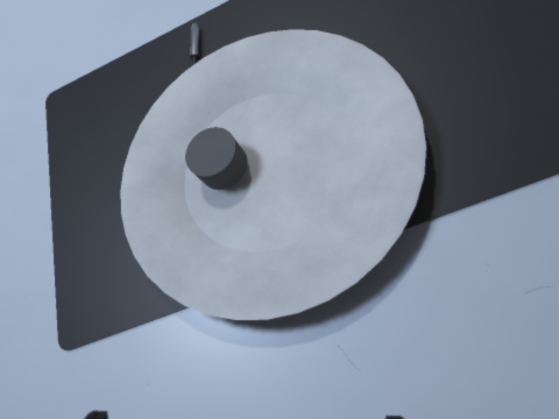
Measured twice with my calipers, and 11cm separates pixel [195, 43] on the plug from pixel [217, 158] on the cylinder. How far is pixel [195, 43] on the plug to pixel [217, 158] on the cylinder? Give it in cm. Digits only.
11
